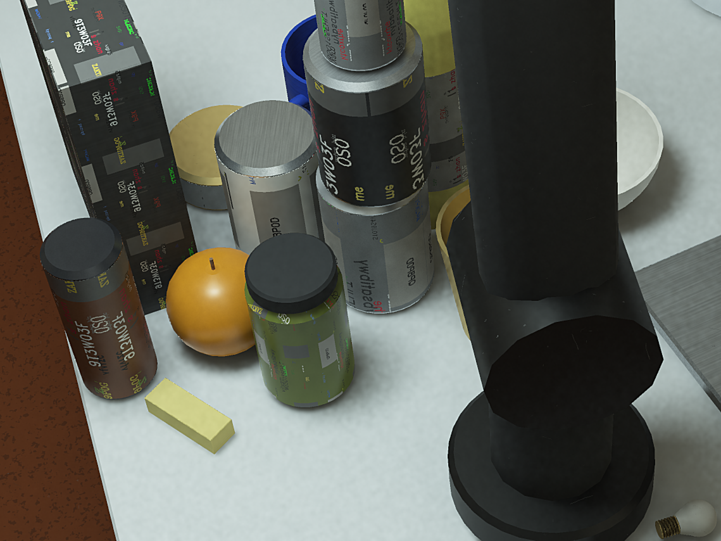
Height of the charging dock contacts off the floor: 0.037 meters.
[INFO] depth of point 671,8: 1.345 meters
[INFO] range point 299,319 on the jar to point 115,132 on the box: 0.167 meters
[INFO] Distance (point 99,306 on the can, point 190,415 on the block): 0.1 meters
